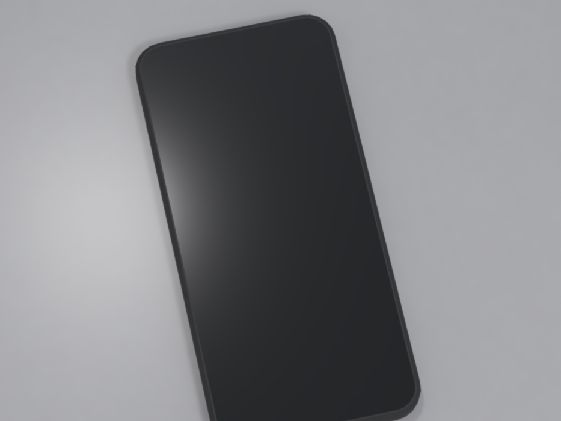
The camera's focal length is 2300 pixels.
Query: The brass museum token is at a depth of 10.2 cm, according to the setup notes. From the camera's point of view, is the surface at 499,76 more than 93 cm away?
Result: no
